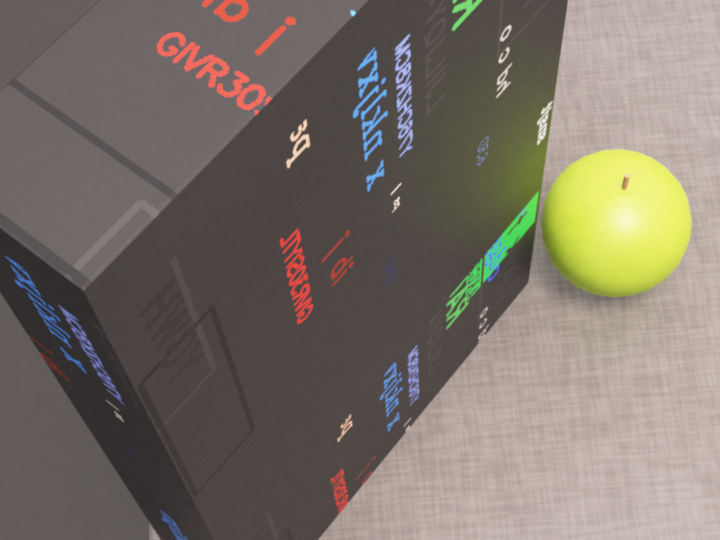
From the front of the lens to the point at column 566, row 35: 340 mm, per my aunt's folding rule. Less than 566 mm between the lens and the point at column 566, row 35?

Yes

